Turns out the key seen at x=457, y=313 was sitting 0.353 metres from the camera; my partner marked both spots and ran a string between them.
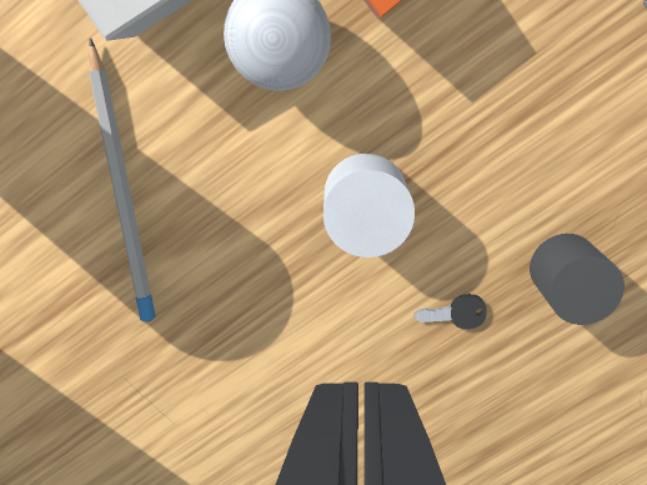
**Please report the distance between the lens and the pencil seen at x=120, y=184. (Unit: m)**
It's 0.325 metres away.

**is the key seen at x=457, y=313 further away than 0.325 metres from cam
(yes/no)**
Yes

